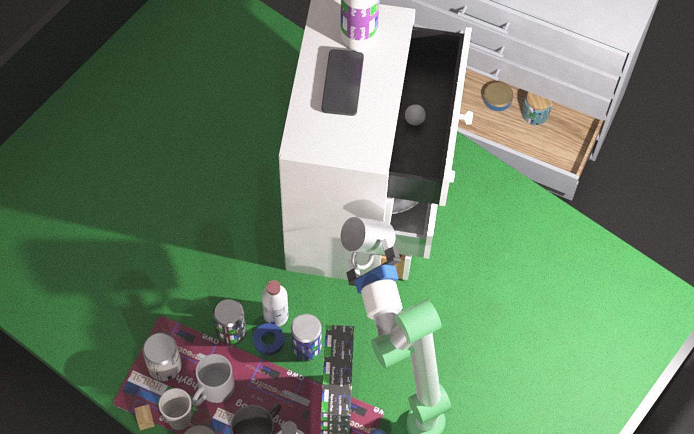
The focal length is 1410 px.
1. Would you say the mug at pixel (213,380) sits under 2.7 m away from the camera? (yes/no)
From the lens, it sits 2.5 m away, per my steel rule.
Yes
